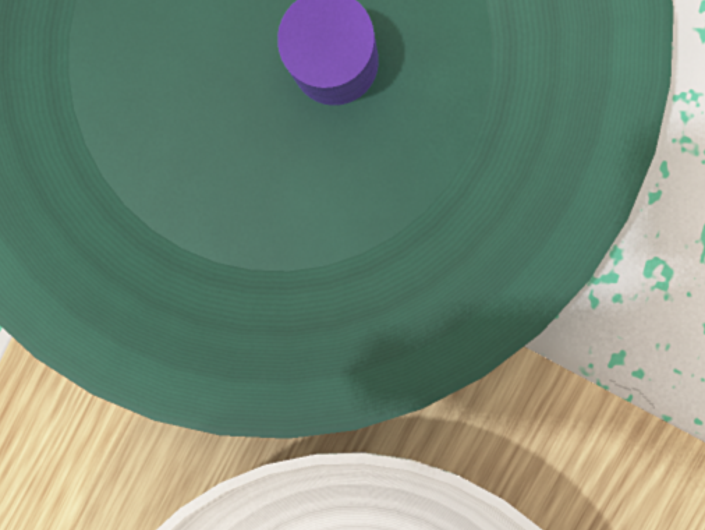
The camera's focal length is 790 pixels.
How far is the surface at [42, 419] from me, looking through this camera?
0.297 m
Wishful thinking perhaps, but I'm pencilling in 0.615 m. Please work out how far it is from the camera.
0.297 m
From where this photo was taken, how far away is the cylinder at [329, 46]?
0.256 m
